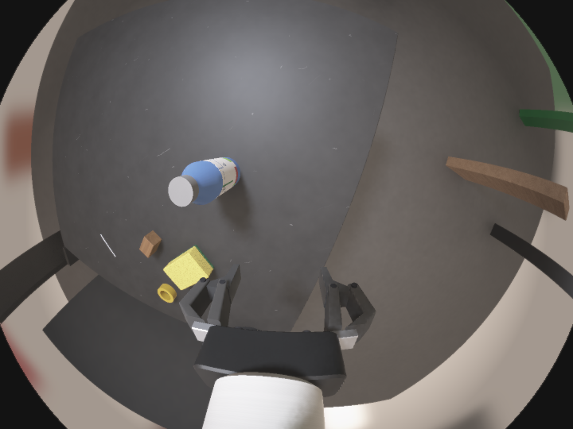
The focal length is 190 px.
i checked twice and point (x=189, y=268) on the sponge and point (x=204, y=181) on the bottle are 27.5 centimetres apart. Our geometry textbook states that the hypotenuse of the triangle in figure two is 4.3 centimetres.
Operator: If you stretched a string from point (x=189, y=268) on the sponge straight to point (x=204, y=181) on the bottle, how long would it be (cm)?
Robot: 27.5 centimetres
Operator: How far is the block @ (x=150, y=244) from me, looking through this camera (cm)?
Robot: 39.8 centimetres
